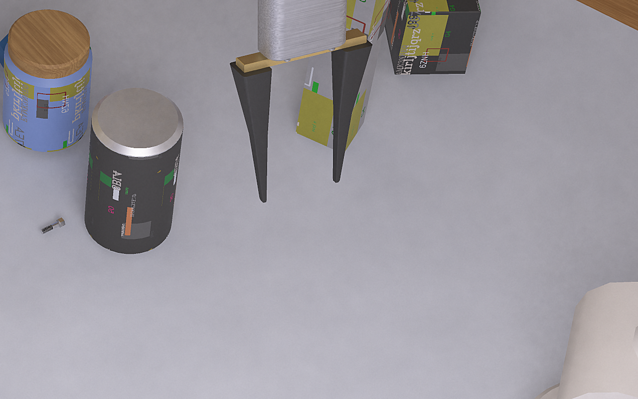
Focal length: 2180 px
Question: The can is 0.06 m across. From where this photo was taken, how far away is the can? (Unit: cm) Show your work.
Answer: Physical span = 6.0 cm (given)
Endpoints: (87, 167), (177, 174)
Apparent span = √((177 - 87)² + (174 - 167)²) = 90 px
Depth = focal length · physical span / apparent span = 2180 · 6.0 / 90 = 145.3 cm
